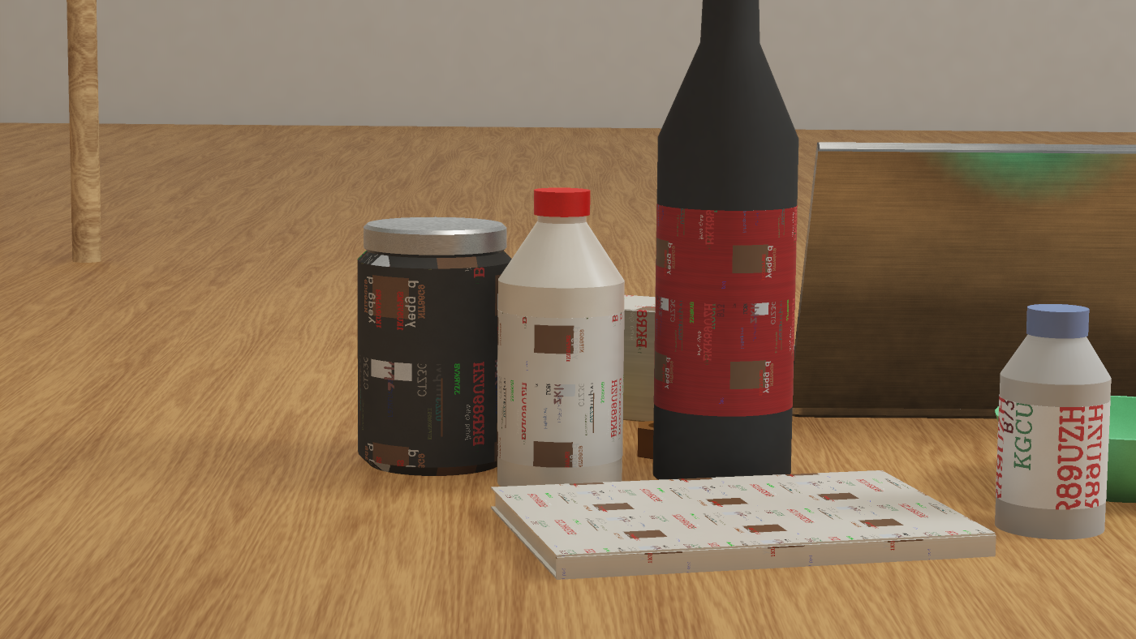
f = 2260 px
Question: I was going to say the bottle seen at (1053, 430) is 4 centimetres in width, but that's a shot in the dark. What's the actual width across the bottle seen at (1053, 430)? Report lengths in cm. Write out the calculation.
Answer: Depth ≈ 111.0 cm
Endpoints: (998, 419), (1108, 423)
Size in pixels = √((1108 − 998)² + (423 − 419)²) = 110 px
True size = depth × size in pixels / focal length = 111.0 × 110 / 2260 = 5.4 cm
